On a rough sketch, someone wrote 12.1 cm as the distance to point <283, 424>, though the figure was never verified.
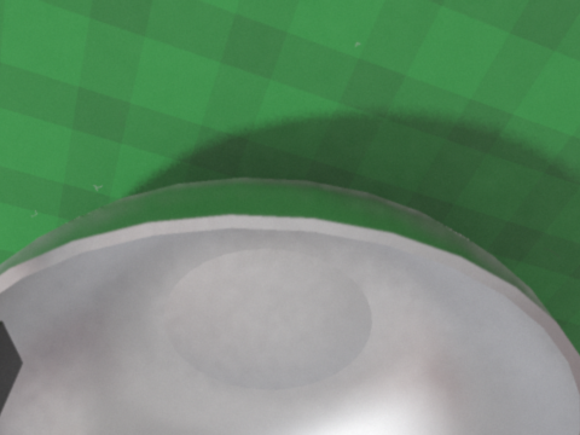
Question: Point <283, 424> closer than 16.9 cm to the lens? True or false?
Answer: False

